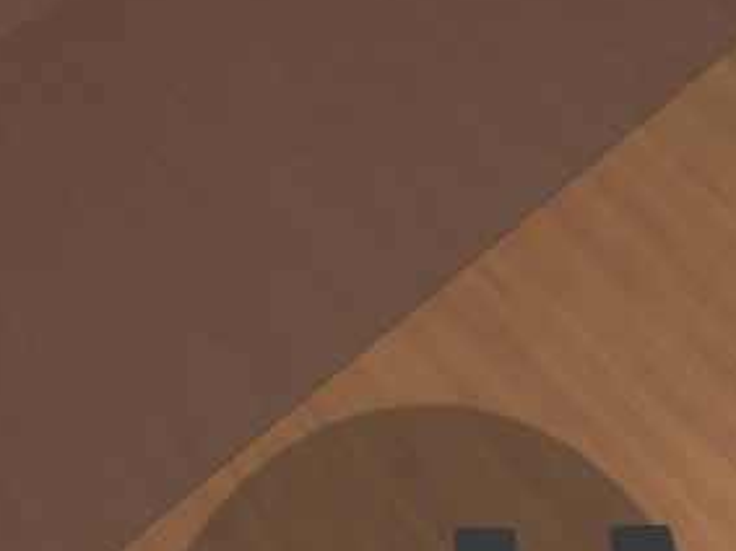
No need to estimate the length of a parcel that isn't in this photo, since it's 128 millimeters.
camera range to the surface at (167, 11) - 1470 millimeters
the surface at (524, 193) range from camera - 1204 millimeters
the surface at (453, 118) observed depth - 1272 millimeters
